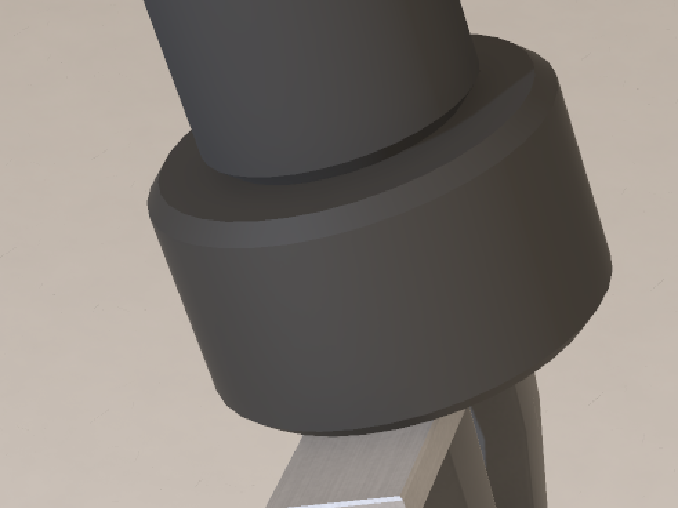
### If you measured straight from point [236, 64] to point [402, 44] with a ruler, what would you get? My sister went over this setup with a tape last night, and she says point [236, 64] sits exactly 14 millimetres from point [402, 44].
14 millimetres

